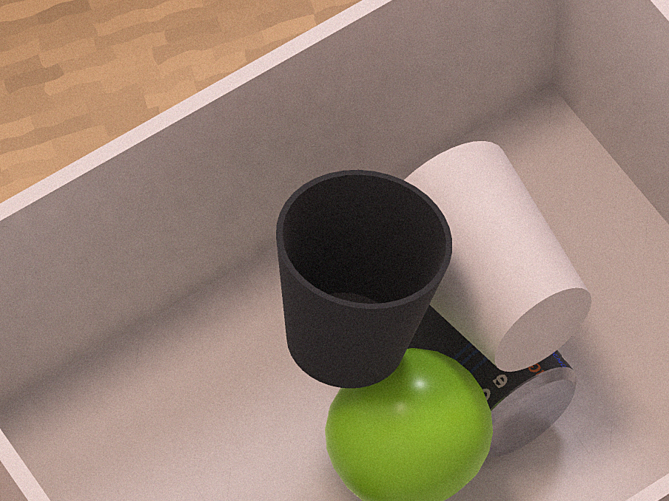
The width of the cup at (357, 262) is 8cm.
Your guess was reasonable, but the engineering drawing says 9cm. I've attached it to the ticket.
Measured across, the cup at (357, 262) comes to 9cm.
